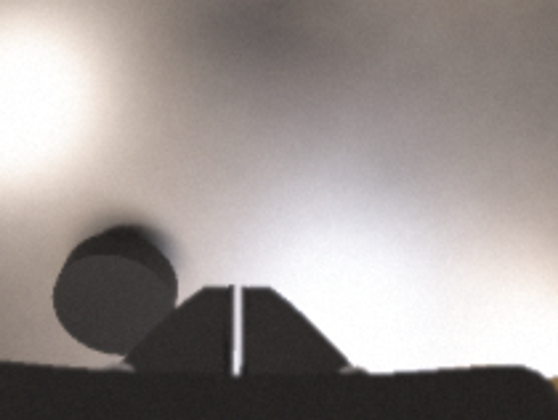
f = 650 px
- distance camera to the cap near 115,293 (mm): 239
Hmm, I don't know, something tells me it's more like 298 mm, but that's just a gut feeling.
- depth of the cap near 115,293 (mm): 239
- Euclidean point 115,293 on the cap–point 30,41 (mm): 98
